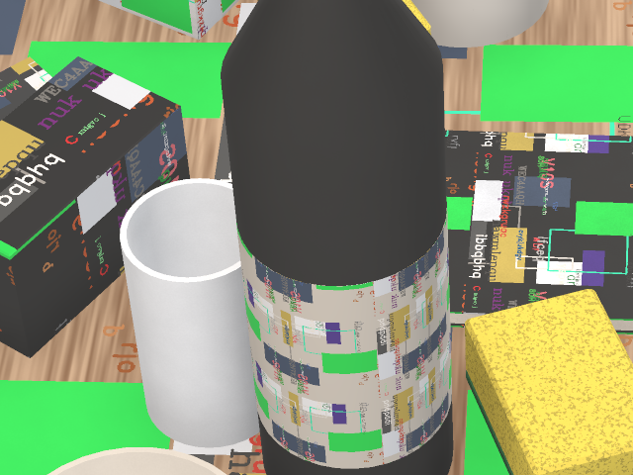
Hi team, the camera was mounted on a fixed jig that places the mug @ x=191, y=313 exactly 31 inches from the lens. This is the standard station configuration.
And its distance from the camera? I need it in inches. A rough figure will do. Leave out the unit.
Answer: 31
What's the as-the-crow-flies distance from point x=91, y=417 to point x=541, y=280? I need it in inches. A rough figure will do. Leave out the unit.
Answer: 6
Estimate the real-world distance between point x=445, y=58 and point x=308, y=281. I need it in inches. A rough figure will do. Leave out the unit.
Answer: 10
